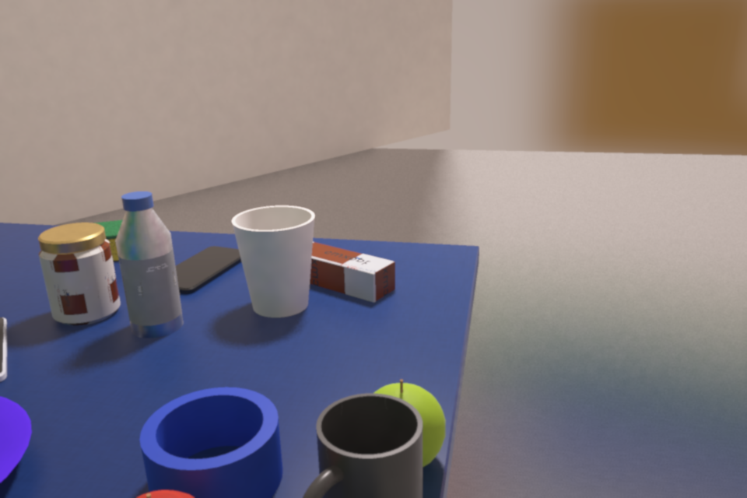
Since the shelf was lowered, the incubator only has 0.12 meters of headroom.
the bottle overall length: 0.157 meters
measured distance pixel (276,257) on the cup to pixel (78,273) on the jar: 0.216 meters
